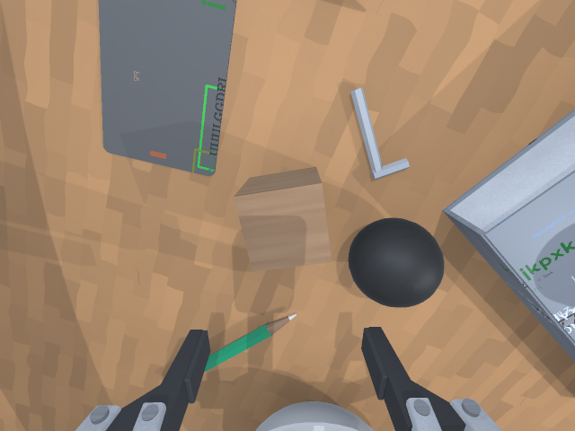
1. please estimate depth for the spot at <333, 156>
about 120 millimetres
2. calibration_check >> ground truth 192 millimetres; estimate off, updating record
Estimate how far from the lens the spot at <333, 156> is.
192 millimetres
